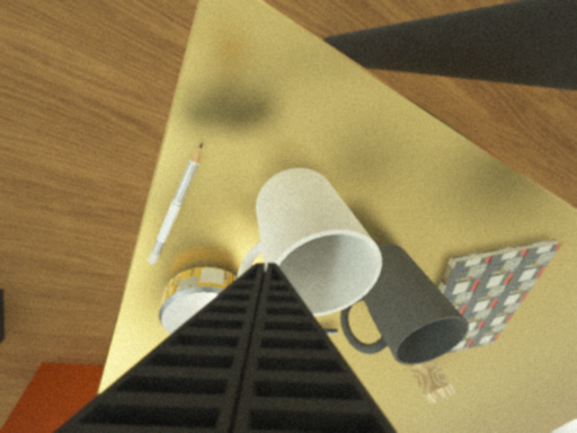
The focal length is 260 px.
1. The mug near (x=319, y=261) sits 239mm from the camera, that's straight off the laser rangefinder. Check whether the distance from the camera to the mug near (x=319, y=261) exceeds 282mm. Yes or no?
no
